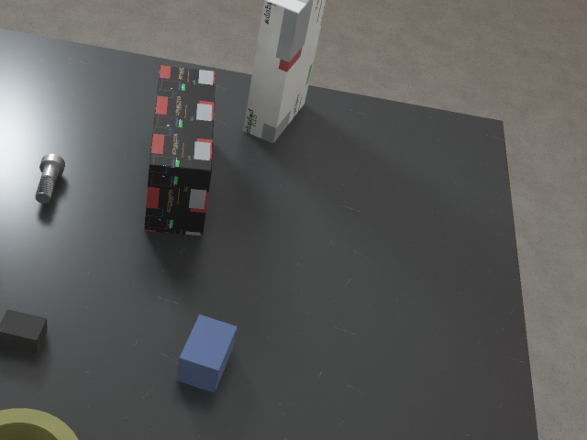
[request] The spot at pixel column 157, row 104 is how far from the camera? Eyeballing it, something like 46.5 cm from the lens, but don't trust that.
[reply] I'd say 98.8 cm.
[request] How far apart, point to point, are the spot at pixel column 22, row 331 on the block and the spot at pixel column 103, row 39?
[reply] roughly 187.1 cm
